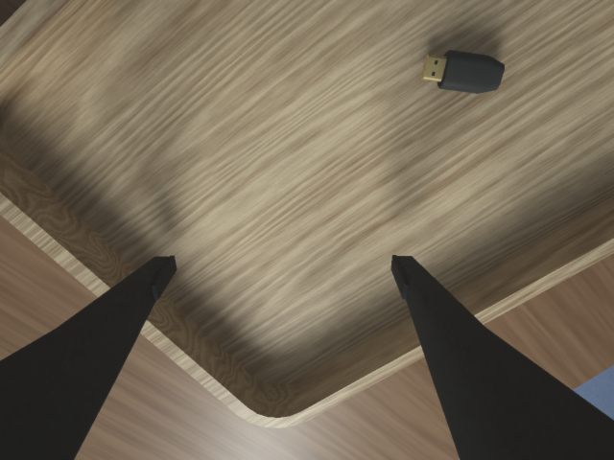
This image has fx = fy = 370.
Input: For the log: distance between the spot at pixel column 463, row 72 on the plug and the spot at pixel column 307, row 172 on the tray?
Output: About 2.6 inches, straight-line.
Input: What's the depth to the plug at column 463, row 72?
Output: Somewhere near 5.1 inches.
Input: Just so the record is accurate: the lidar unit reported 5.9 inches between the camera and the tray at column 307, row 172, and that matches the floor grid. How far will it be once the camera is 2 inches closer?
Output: That would be 3.9 inches.
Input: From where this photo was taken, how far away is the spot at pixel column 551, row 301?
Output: The depth is 7.3 inches.
